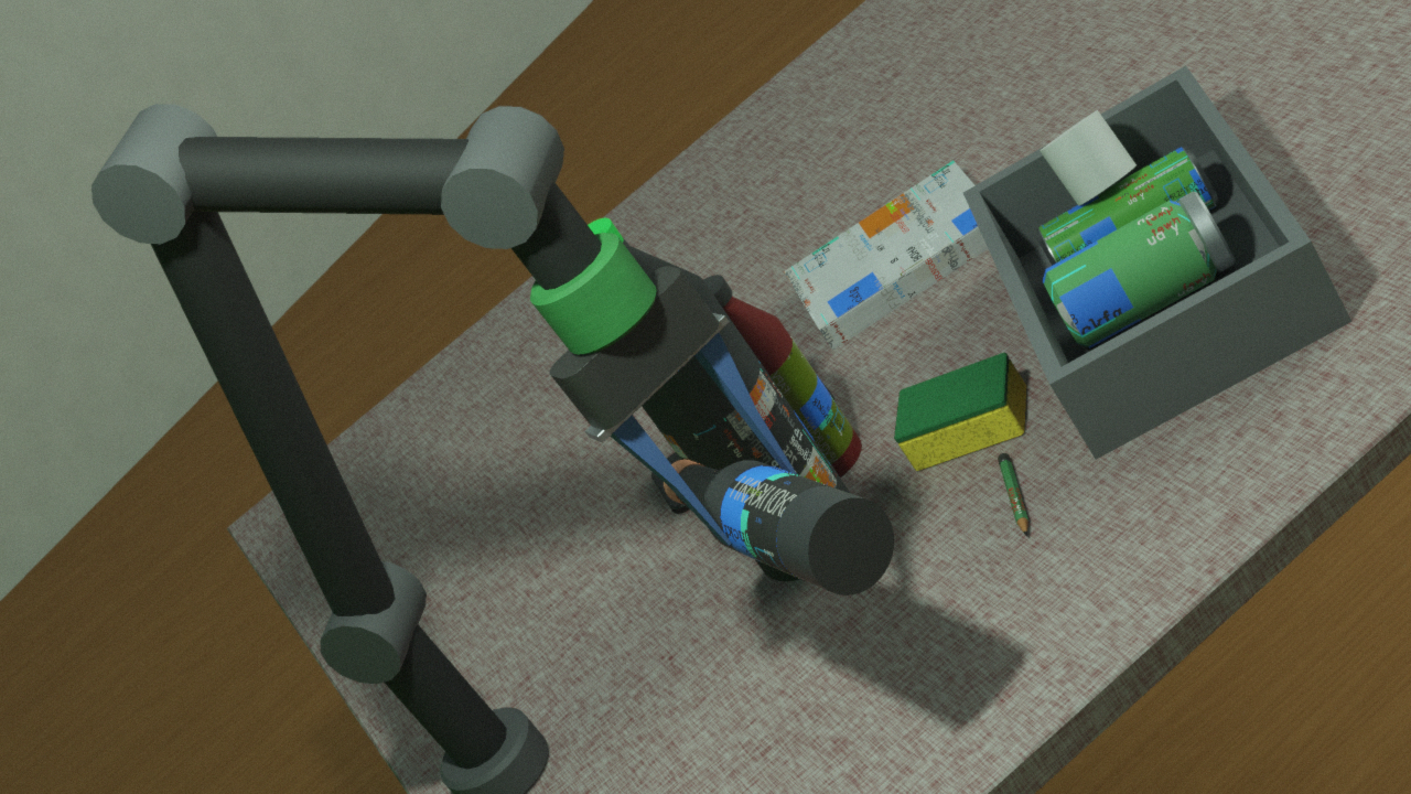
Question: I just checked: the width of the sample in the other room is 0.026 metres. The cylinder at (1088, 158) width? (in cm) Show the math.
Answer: Depth ≈ 176.9 cm
Edge pixels: (1059, 178), (1117, 138)
Apparent size = √((1117 − 1059)² + (178 − 138)²) = 70 px
Focal length ≈ 2320 px
Physical size = depth × apparent size ÷ focal length = 176.9 × 70 ÷ 2320 = 5.3 cm
